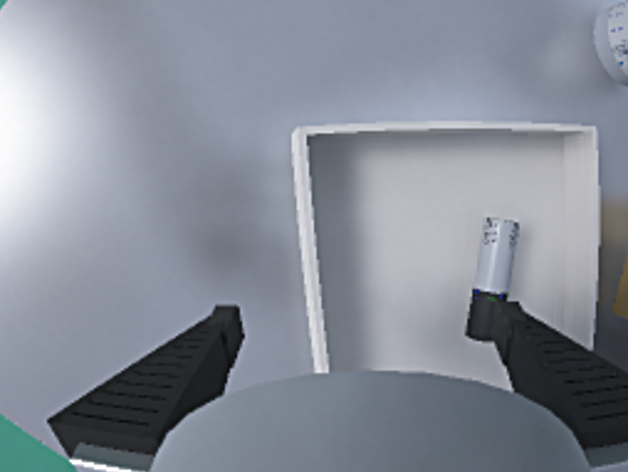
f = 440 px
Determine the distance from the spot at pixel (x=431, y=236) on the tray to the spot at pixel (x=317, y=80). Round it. Roughly 11 cm
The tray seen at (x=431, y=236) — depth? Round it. Roughly 24 cm
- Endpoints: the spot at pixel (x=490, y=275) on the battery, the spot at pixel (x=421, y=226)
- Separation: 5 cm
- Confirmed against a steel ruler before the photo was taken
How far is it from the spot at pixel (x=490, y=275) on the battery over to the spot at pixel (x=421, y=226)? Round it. 5 cm
